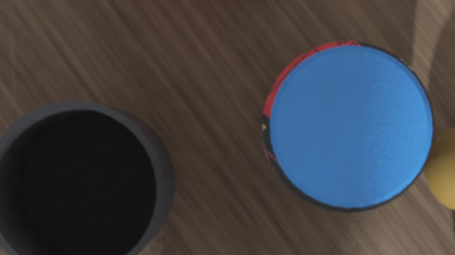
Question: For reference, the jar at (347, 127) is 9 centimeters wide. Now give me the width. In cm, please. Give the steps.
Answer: Physical size = 9.0 cm (given)
Answer: 9.0 cm
